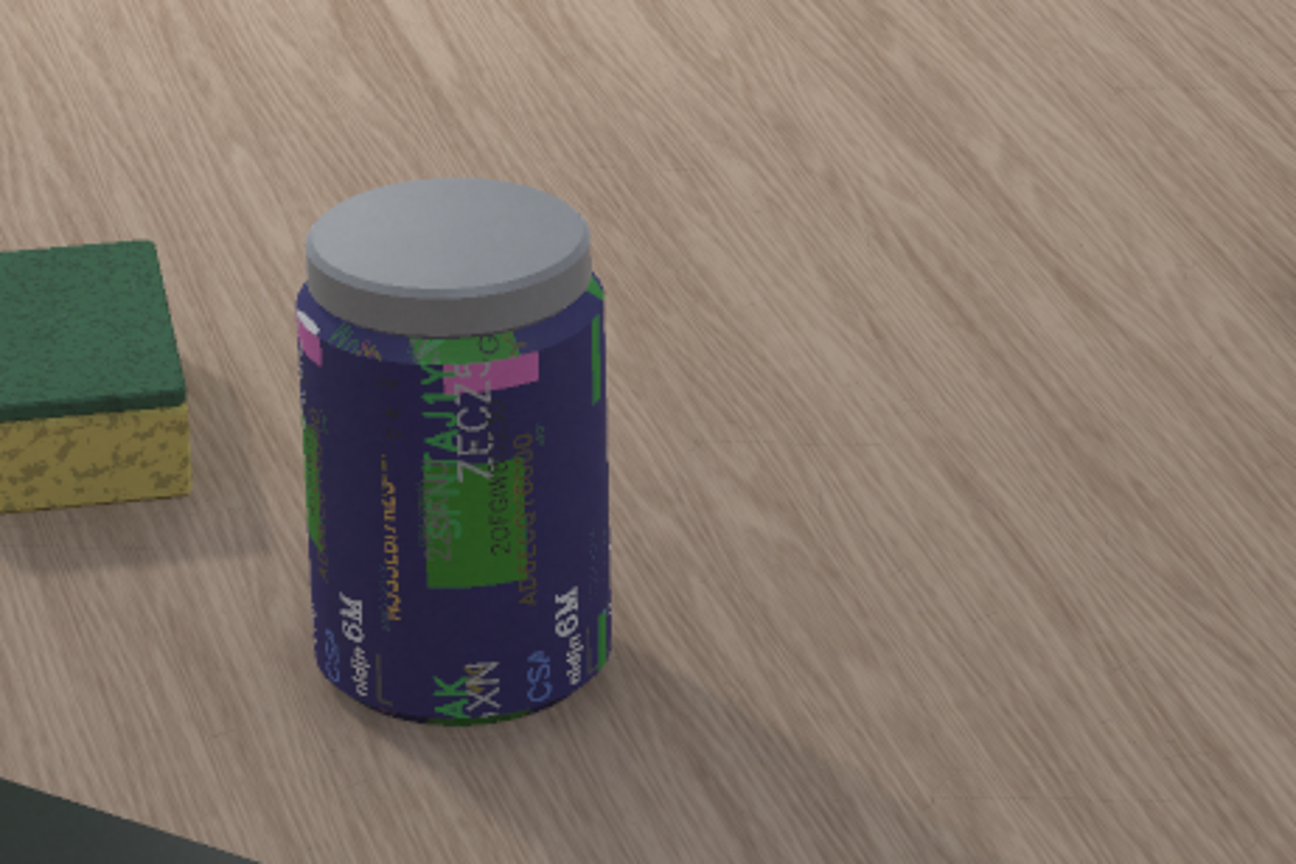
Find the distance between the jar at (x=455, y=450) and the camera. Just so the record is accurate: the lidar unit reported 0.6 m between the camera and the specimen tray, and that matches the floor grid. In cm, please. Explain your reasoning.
True size ≈ 15.2 cm
Edges: (447, 178), (459, 724)
Apparent size = √((459 - 447)² + (724 - 178)²) = 546 px
Focal length ≈ 4990 px
Distance = focal length × true size / apparent size = 4990 × 15.2 / 546 = 138.9 cm
